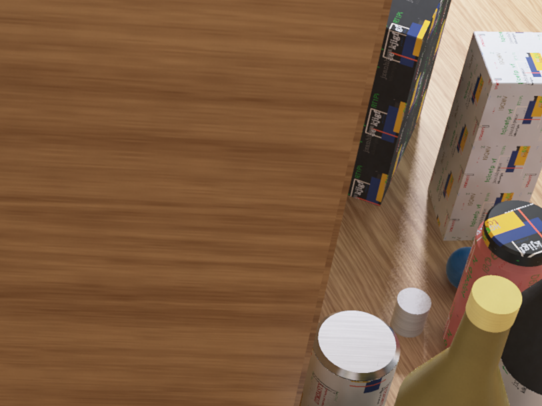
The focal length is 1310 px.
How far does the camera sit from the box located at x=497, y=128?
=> approx. 112.2 cm
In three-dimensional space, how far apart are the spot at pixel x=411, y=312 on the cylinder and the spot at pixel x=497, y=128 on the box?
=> approx. 17.4 cm
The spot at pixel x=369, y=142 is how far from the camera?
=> approx. 119.4 cm
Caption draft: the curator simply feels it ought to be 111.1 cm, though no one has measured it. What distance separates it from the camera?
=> approx. 119.4 cm
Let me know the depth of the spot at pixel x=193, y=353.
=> approx. 84.6 cm
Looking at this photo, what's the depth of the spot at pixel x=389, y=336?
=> approx. 97.5 cm
